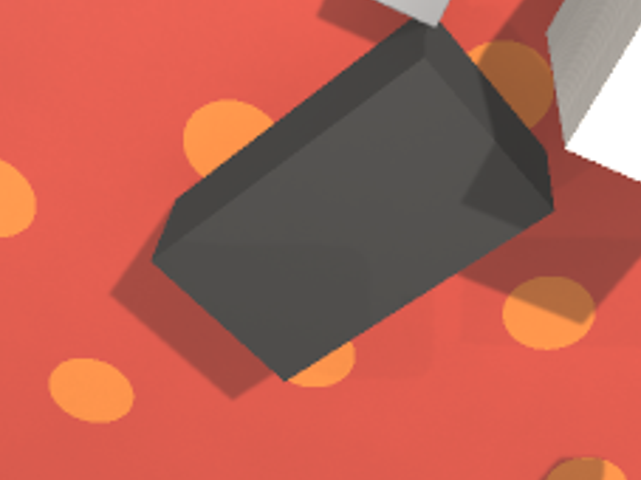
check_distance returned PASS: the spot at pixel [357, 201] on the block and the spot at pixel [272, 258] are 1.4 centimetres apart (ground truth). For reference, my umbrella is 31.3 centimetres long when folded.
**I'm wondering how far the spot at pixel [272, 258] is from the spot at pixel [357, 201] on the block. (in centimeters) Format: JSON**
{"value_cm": 1.4}

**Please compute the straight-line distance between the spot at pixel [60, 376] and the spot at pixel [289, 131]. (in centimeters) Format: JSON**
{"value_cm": 6.3}

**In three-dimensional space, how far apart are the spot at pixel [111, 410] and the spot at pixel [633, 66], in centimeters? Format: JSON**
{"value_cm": 10.7}

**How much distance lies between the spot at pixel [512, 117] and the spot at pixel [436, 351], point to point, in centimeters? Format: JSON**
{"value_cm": 4.2}

